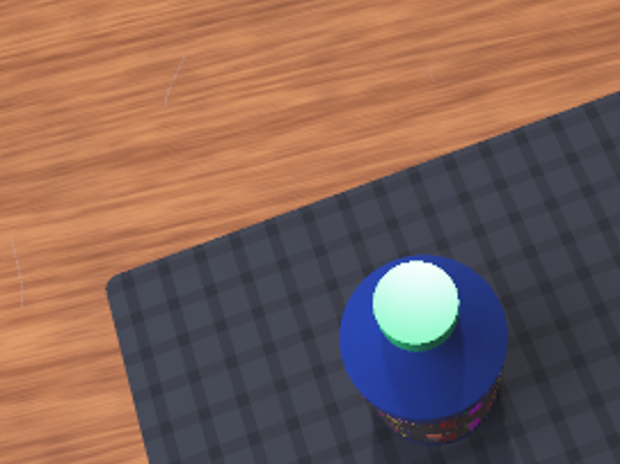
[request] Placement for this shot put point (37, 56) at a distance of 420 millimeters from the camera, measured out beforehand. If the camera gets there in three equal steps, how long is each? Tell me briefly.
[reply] That comes to 140 millimeters.
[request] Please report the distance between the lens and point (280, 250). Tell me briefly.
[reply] 357 millimeters from the camera.
